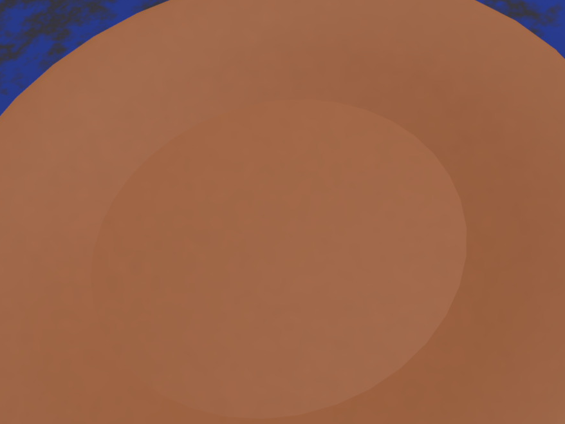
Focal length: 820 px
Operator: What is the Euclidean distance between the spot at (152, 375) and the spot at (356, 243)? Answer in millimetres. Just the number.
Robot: 63
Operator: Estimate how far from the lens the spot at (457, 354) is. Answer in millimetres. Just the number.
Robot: 190
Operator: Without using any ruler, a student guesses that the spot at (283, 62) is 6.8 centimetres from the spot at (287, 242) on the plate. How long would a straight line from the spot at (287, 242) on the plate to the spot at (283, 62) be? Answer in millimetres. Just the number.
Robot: 65
